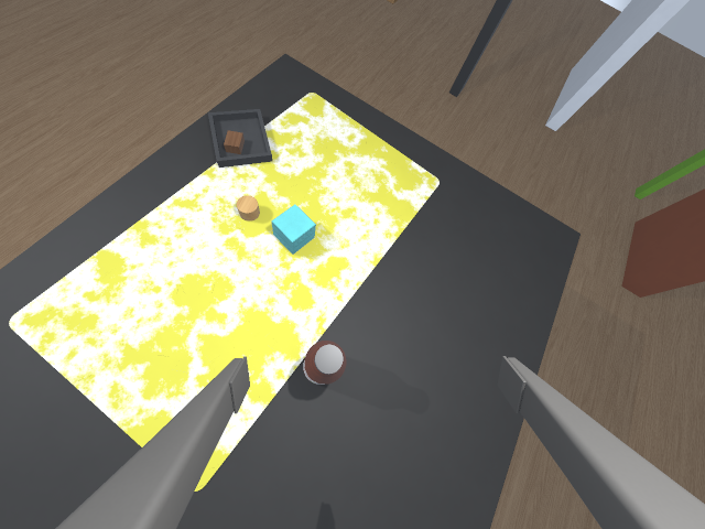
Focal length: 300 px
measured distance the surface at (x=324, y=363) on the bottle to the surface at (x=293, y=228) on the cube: 22.9 cm
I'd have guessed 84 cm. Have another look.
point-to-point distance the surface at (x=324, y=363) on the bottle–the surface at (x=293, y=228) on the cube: 22.9 cm
